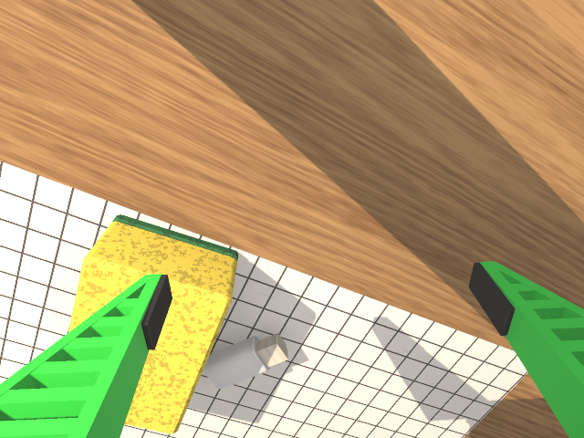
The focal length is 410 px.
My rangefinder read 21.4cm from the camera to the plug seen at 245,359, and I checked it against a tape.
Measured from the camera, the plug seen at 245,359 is 21.4cm away.
